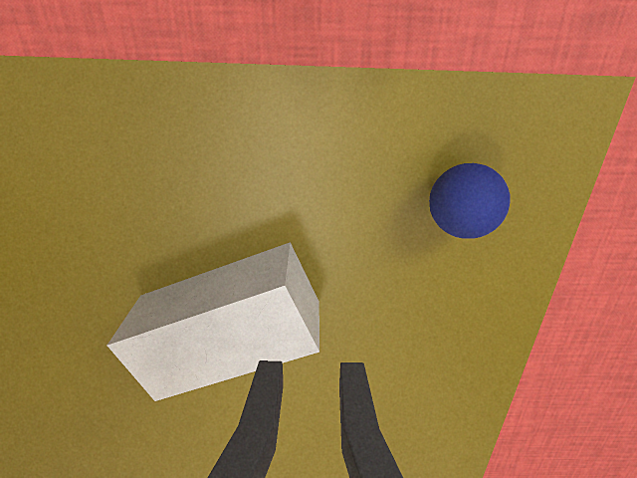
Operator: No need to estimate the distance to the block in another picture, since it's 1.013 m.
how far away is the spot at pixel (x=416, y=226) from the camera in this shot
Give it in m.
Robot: 0.234 m
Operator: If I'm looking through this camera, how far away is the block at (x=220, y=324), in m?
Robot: 0.208 m
